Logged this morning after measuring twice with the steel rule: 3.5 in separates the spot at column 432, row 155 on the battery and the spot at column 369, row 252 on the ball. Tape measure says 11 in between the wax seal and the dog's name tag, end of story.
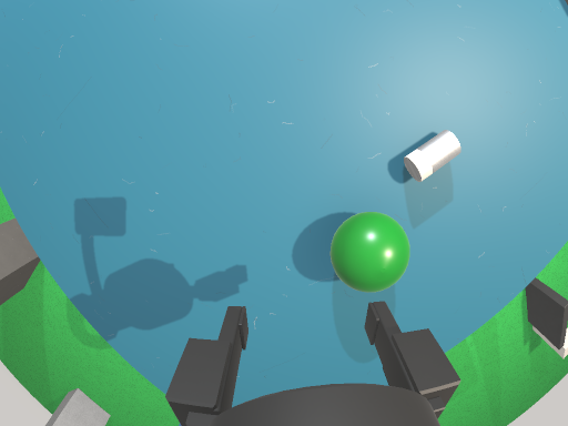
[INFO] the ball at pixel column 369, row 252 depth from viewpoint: 6.3 in
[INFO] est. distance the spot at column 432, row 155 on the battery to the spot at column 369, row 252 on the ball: 3.5 in
